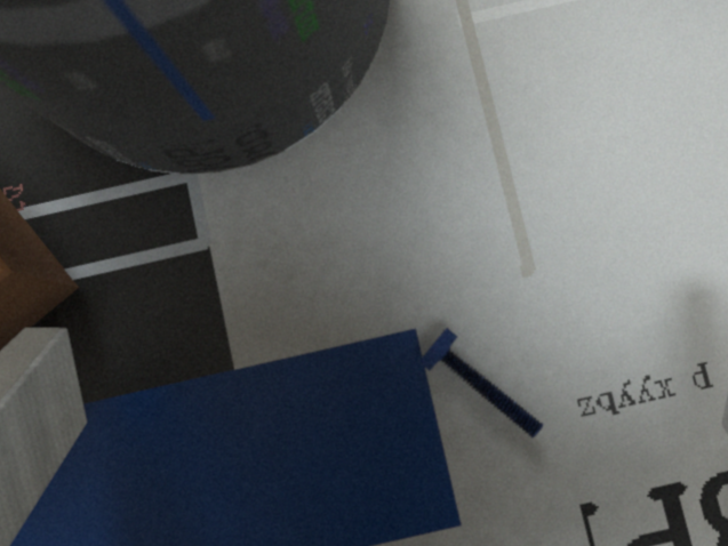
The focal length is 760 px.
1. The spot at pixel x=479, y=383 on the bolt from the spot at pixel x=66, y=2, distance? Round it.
8 centimetres.
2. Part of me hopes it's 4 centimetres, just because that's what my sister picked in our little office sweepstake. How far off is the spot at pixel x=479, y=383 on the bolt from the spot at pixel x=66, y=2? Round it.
8 centimetres.
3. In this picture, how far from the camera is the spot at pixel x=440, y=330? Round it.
12 centimetres.
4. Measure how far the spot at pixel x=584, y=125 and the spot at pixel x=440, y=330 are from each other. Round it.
4 centimetres.
